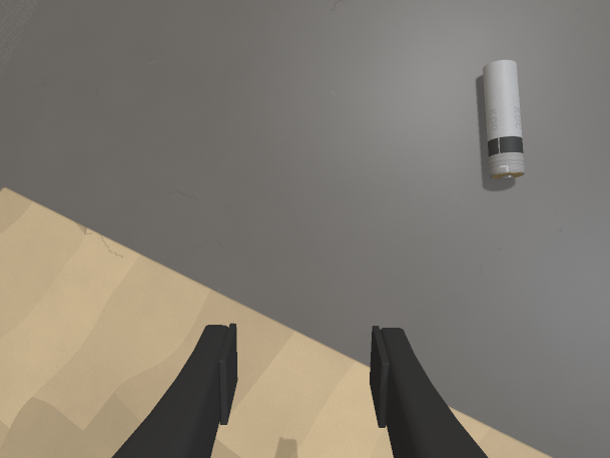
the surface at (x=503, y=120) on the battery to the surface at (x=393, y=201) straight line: 2.3in
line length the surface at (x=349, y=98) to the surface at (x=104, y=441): 7.4in
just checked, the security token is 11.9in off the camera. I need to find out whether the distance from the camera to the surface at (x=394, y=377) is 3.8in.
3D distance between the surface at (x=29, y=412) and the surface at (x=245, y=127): 6.3in
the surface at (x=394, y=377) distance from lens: 4in
